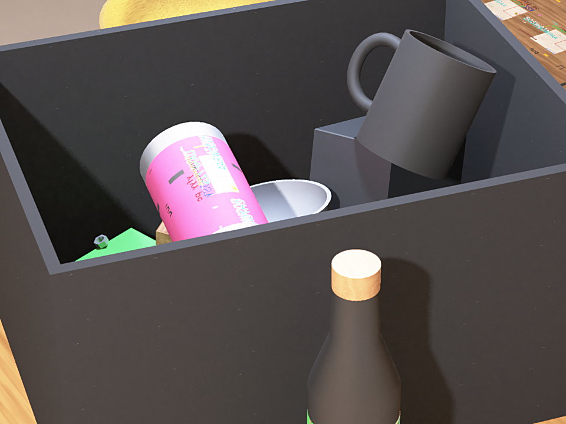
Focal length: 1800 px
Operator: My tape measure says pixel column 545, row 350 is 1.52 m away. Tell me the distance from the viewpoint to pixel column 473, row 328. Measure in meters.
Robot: 1.479m
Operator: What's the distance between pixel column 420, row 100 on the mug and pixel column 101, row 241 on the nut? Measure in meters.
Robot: 0.351m
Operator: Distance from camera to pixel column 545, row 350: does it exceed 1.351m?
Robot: yes
